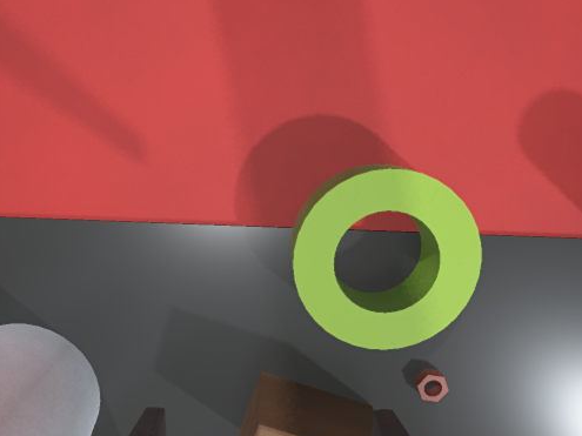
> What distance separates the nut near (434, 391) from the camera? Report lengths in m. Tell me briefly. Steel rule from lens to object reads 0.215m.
Relative to the camera, the nut near (434, 391) sits at a depth of 0.215 m.
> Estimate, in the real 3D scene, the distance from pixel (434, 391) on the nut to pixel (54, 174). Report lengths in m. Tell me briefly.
The Euclidean distance from pixel (434, 391) on the nut to pixel (54, 174) measures 0.184 m.
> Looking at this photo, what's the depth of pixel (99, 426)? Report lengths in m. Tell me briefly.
Pixel (99, 426) has a depth from the camera of 0.215 m.
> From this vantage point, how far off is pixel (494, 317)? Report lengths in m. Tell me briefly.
Along the camera's viewing axis, pixel (494, 317) is 0.213 m out.
